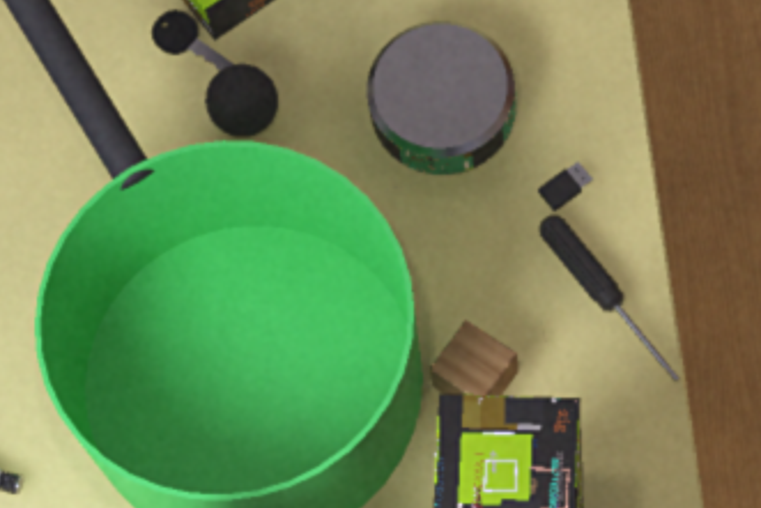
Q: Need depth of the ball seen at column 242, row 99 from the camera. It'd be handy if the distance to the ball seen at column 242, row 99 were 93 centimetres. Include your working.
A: True size ≈ 4.0 cm
Opposite edges: (216, 75), (267, 125)
Apparent size = sqrt((267 - 216)^2 + (125 - 75)^2) = 71 px
Focal length ≈ 2680 px
Distance = focal length * true size / apparent size = 2680 * 4.0 / 71 = 151.0 cm
